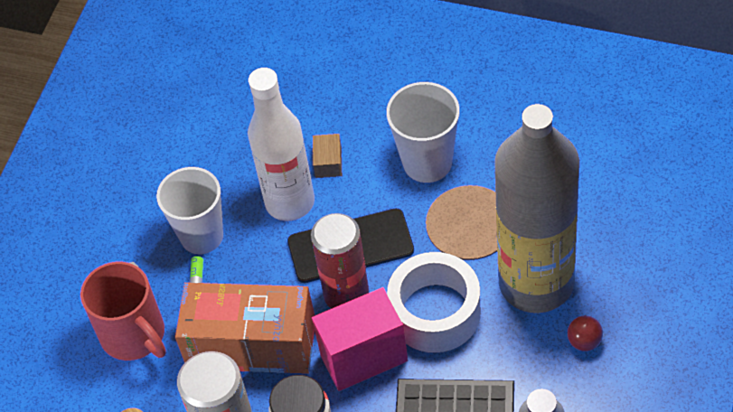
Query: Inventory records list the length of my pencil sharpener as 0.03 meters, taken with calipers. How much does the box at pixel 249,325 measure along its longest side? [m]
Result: 0.15
